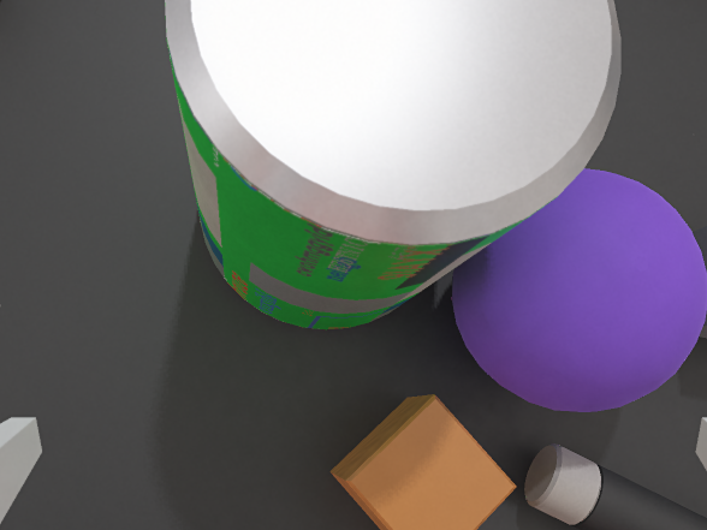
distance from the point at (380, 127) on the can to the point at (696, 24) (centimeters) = 20.3
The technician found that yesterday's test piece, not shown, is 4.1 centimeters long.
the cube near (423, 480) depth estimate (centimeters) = 16.9
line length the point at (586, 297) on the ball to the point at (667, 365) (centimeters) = 2.9
